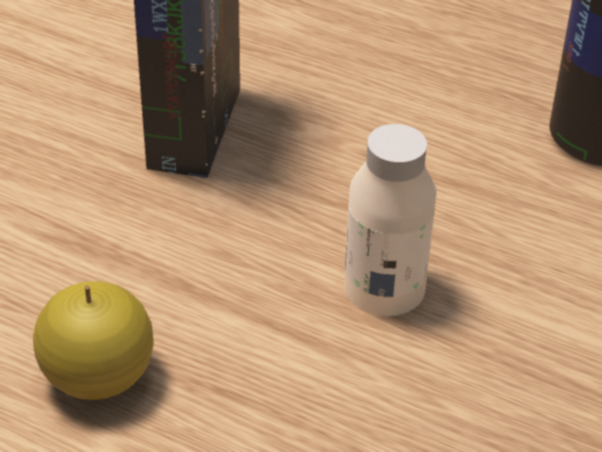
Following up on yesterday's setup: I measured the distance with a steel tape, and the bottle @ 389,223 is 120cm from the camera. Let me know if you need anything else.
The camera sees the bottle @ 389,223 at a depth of 120cm.
